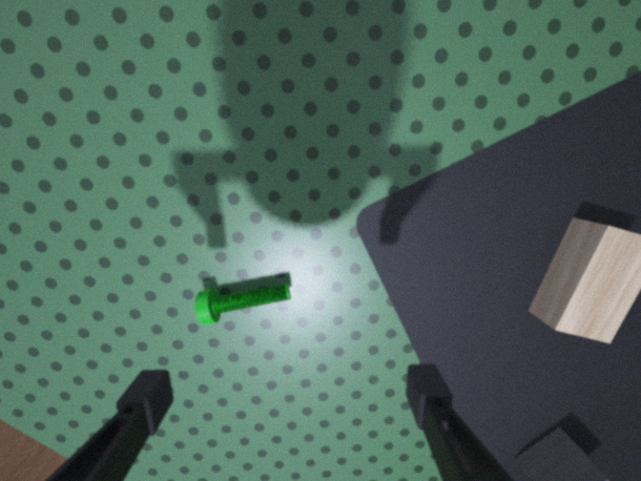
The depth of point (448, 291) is 7.4 in.
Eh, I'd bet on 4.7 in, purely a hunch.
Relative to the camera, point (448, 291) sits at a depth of 7.4 in.
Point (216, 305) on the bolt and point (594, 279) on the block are 7.9 in apart.
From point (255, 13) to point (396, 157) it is 3.8 in.
